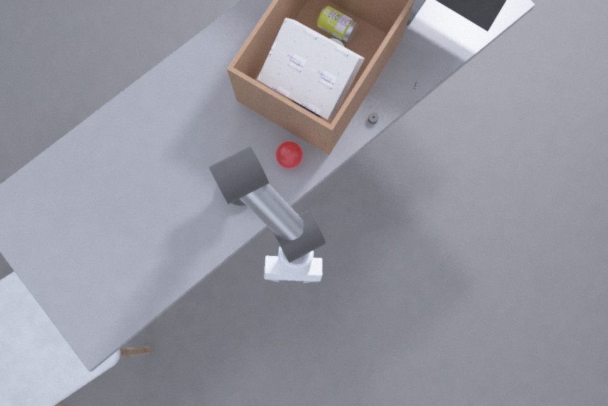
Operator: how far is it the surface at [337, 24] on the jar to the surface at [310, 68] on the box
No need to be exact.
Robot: 25 cm.
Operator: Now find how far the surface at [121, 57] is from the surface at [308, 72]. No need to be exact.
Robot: 143 cm.
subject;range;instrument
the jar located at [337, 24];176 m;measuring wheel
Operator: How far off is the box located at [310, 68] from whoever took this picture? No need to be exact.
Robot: 159 cm.
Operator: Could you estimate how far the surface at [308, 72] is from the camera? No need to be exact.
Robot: 159 cm.
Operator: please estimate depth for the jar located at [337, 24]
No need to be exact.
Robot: That 176 m doesn't fit this picture. I'd estimate 176 cm.
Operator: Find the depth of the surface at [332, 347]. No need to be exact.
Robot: 251 cm.
